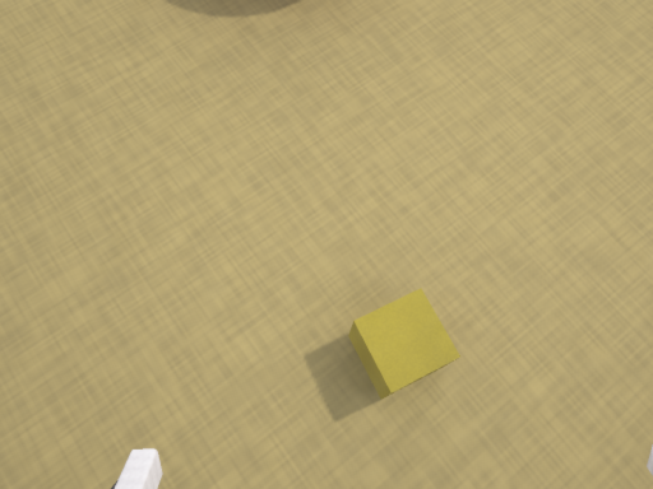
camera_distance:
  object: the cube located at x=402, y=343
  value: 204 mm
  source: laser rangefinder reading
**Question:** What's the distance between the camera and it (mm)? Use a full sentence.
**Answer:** The camera sees the cube located at x=402, y=343 at a depth of 204 millimeters.

